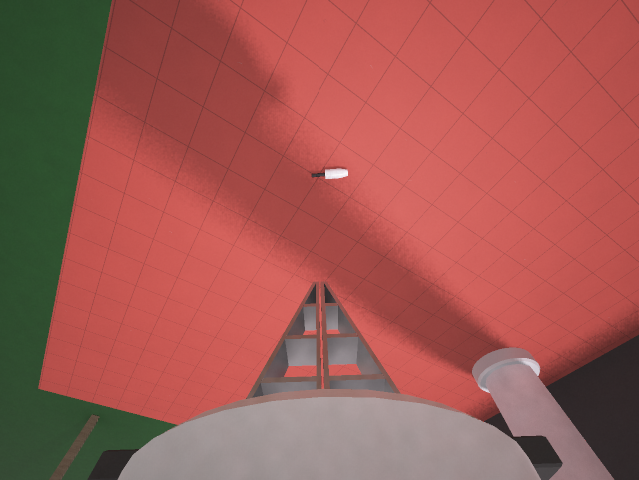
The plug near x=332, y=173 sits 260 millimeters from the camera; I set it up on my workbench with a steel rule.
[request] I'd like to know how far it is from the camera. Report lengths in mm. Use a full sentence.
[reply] The plug near x=332, y=173 is at a depth of 260 mm.
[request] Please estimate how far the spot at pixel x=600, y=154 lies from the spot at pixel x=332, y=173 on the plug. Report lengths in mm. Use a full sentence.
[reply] As the crow flies, the spot at pixel x=332, y=173 on the plug to the spot at pixel x=600, y=154 is 259 mm.
